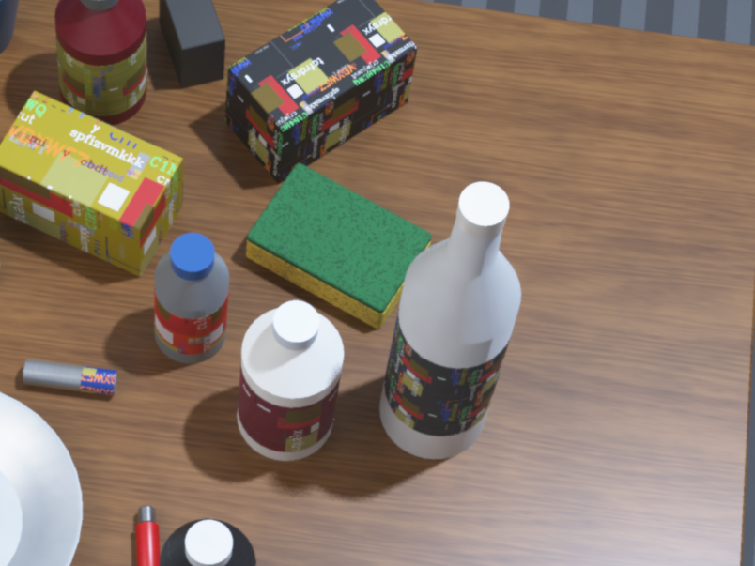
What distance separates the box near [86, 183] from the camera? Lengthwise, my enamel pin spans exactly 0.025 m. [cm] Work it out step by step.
True size: about 13.9 cm
Edge pixels: (0, 142), (172, 222)
Apparent size = sqrt((172 - 0)^2 + (222 - 142)^2) = 190 px
Focal length: about 2390 px
Depth = focal length * true size / apparent size = 2390 * 13.9 / 190 = 174.8 cm
